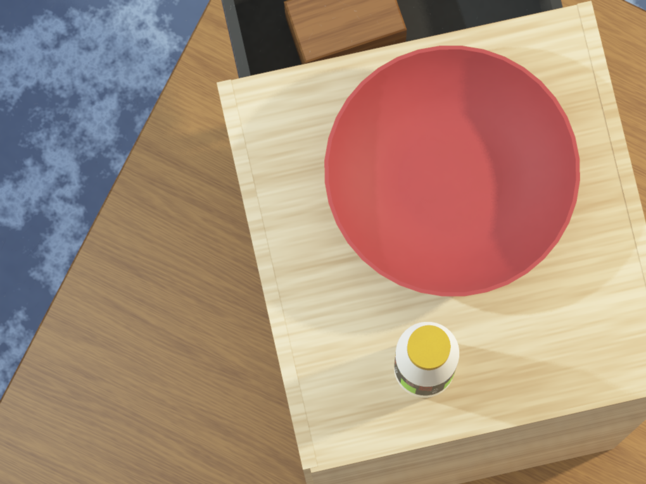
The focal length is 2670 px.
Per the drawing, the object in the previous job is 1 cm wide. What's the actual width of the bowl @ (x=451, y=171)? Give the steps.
Distance ≈ 193.7 cm
Opposite edges: (324, 171), (579, 171)
Size in pixels = 579 - 324 = 255 px
Real size = distance × size in pixels / focal length = 193.7 × 255 / 2670 = 18.5 cm
